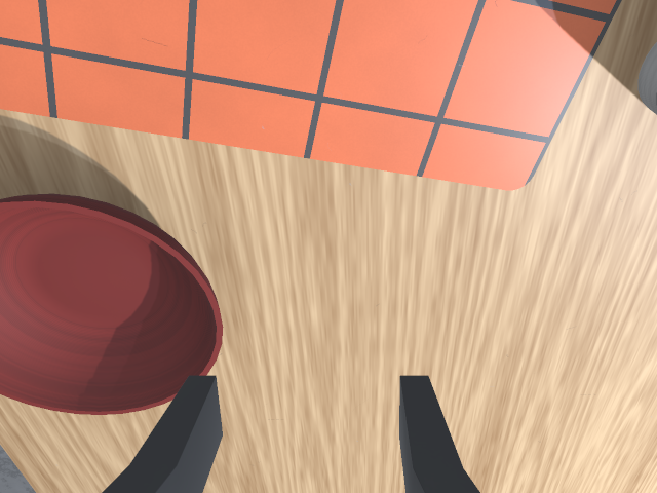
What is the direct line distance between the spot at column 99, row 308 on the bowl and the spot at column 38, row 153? 9.1 centimetres
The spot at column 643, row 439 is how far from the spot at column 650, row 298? 15.6 centimetres
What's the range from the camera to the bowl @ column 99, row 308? 28.9 centimetres
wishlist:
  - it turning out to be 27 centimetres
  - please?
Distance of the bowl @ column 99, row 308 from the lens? 28.9 centimetres
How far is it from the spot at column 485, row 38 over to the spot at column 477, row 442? 29.4 centimetres
